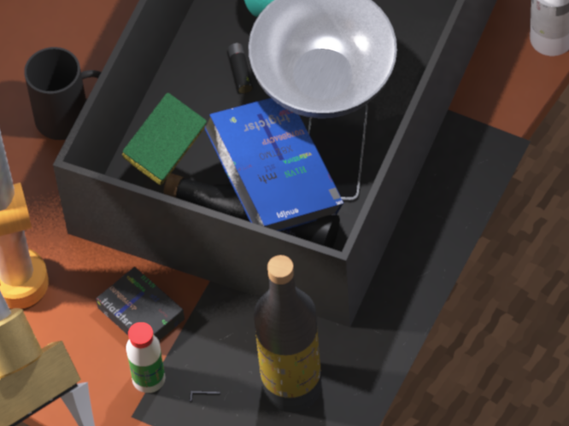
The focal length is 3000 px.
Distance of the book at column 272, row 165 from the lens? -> about 3.85 metres
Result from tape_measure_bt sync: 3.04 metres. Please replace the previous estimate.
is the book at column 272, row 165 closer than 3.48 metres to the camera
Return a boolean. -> true
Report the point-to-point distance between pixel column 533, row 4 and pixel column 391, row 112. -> about 0.19 metres
